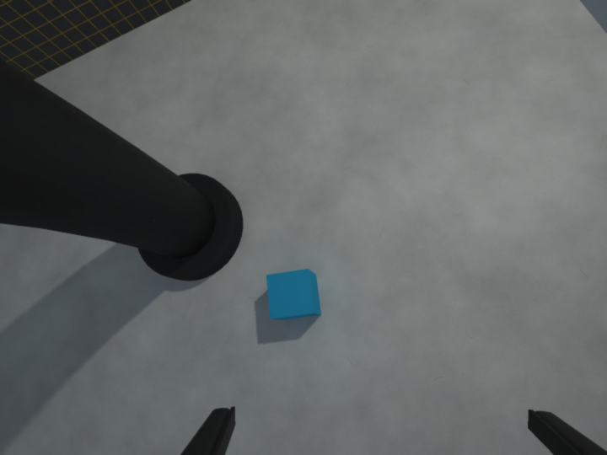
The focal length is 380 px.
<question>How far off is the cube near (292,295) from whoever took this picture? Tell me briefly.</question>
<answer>265 mm, roughly.</answer>
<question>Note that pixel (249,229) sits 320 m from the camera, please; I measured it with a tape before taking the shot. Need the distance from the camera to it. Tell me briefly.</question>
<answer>It looks closer to 319 mm, so I'd double-check that 320 m.</answer>
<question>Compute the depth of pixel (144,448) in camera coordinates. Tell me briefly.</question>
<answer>291 mm.</answer>
